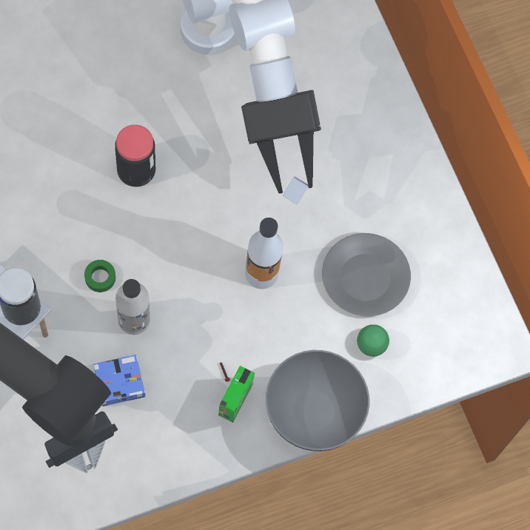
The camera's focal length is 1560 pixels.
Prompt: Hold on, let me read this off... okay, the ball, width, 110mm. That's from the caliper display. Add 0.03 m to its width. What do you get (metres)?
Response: 0.14

